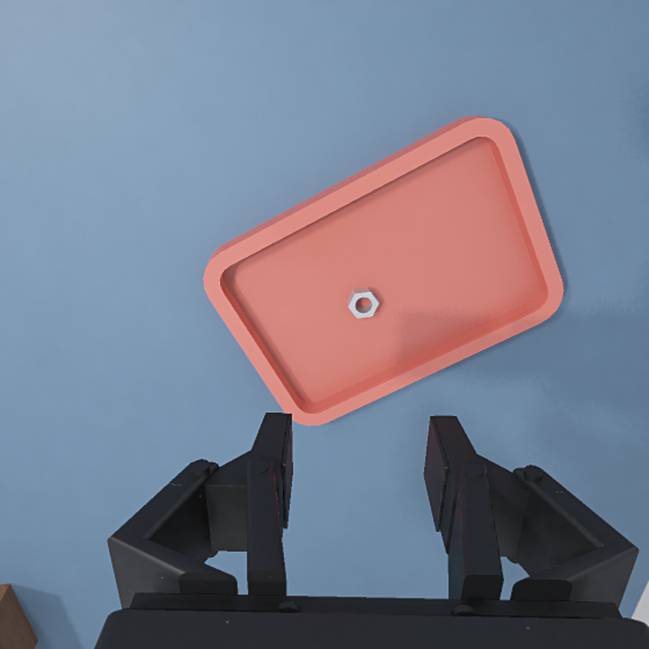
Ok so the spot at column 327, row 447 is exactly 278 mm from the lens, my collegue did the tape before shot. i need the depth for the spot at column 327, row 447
278 mm
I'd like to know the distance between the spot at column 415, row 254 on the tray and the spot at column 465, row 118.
57 mm
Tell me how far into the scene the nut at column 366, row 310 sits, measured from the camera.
239 mm
